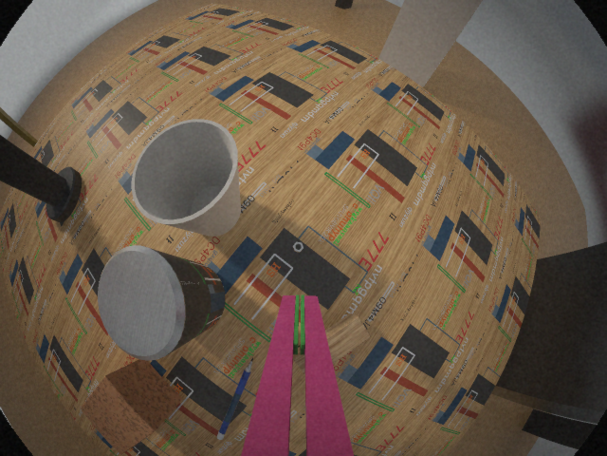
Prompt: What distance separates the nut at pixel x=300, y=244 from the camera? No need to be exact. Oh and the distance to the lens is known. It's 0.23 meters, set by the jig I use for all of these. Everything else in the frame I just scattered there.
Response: 0.23 meters

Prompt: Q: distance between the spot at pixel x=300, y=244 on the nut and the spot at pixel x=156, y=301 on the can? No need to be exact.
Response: 0.15 meters

